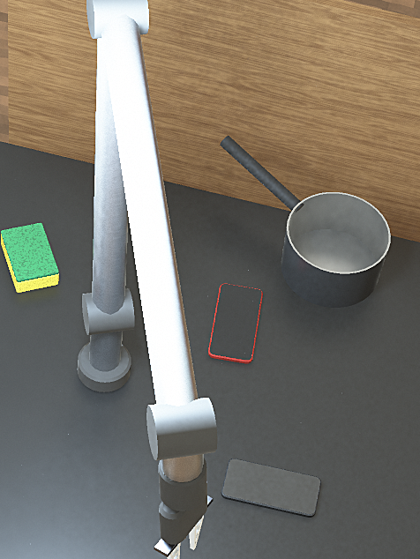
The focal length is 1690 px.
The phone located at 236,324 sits 2.7 meters from the camera.
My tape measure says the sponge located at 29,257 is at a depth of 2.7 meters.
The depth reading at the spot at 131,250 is 2.8 meters.
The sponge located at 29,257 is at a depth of 2.7 meters.
